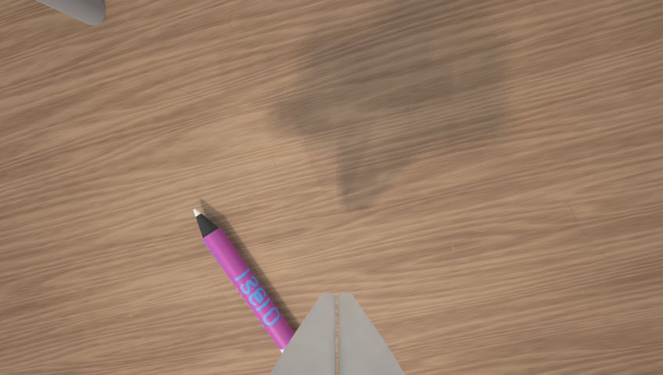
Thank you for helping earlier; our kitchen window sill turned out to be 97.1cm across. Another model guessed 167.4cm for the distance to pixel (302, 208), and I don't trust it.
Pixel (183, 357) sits 19.7cm from the camera.
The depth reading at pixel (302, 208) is 17.3cm.
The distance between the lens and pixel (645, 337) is 17cm.
